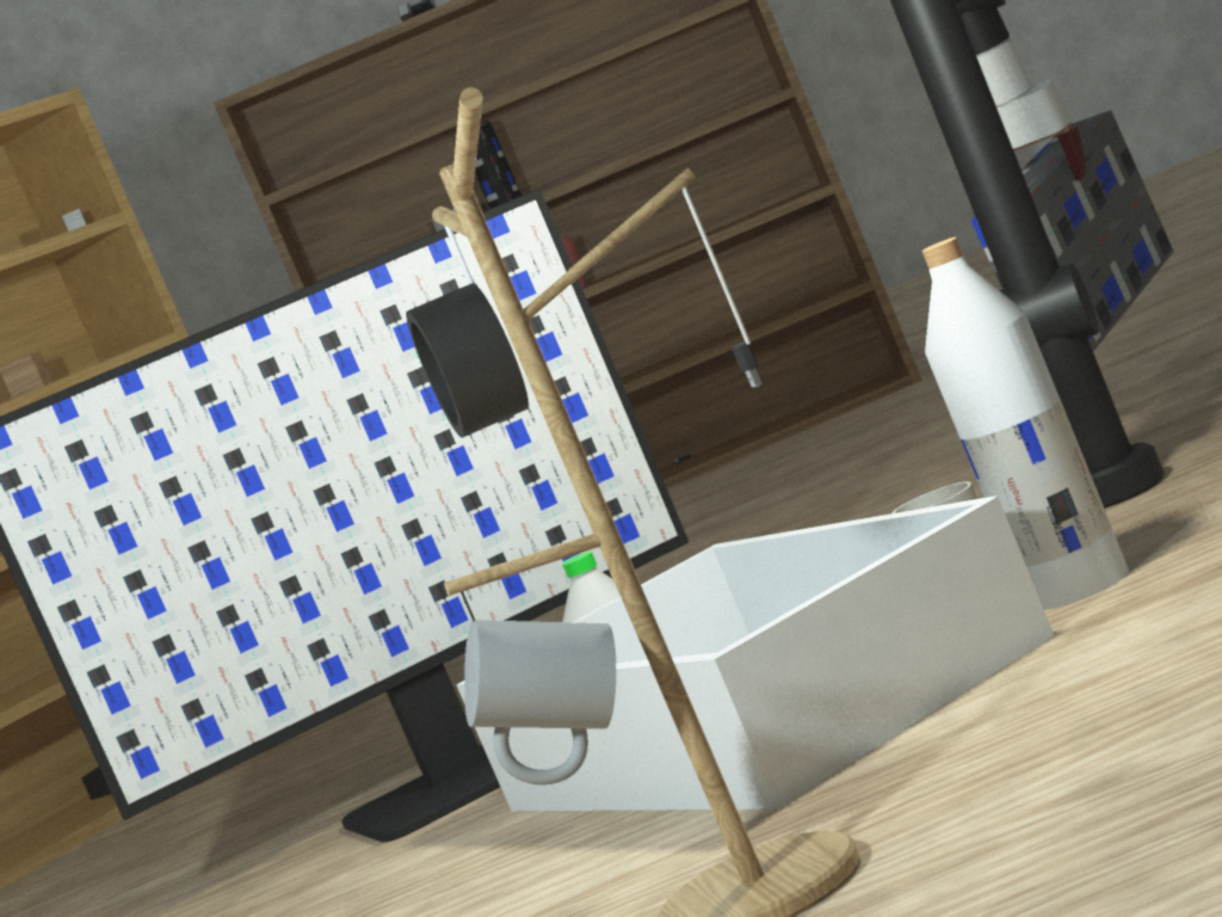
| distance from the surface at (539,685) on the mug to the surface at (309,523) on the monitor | 0.77 meters. |
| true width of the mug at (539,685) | 0.09 meters. |
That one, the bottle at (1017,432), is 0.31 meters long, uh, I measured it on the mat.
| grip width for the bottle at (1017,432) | 0.09 meters. |
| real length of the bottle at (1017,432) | 0.31 meters. |
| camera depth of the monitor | 2.25 meters. |
